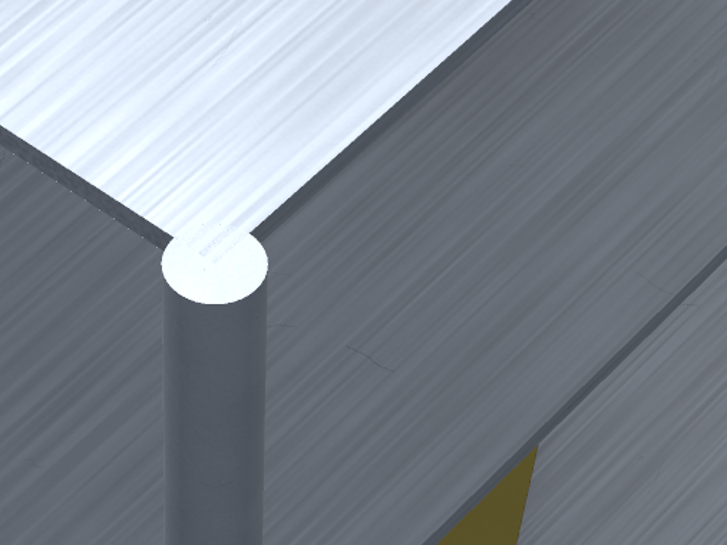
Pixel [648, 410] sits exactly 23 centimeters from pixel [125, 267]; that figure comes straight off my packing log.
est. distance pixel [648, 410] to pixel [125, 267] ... 23 centimeters
